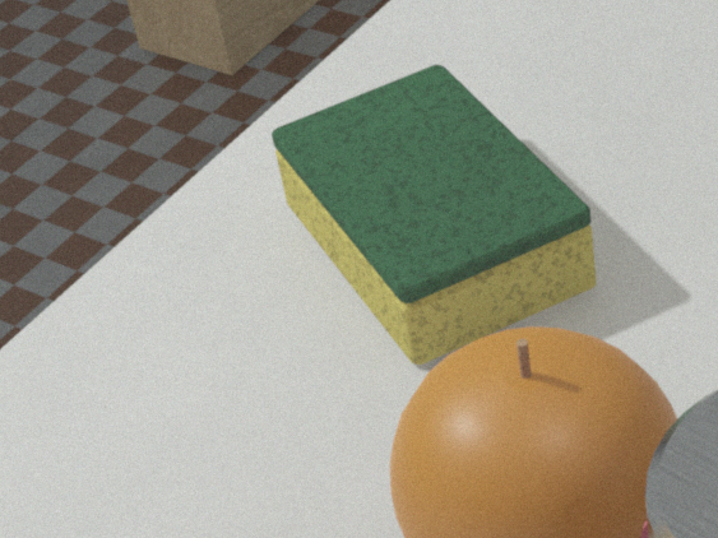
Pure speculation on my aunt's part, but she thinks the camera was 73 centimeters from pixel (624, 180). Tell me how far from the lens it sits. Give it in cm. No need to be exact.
56 centimeters
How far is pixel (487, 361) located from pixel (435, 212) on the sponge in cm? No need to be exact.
11 centimeters
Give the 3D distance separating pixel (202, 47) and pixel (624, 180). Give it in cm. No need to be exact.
177 centimeters
